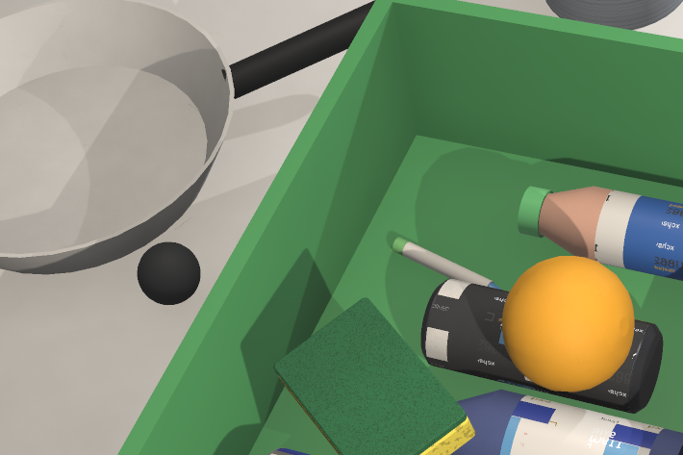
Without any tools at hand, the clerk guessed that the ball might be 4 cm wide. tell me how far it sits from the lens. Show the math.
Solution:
True size ≈ 3.9 cm
Opposite edges: (138, 273), (200, 273)
Size in pixels = 200 - 138 = 62 px
Focal length ≈ 1980 px
Distance = focal length * true size / size in pixels = 1980 * 3.9 / 62 = 124.5 cm
